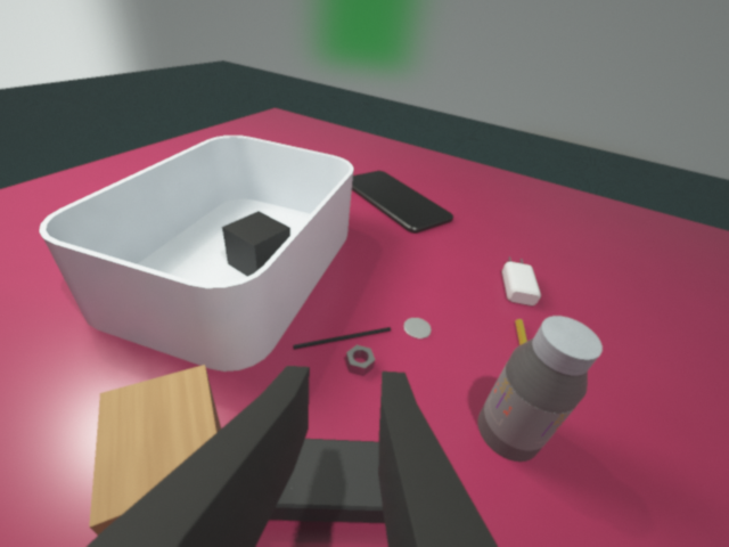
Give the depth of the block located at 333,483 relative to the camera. 195 millimeters
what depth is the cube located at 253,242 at 315 millimeters
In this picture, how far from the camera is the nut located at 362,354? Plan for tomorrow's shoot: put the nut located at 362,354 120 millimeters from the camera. 284 millimeters
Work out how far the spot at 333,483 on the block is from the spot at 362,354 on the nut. 103 millimeters
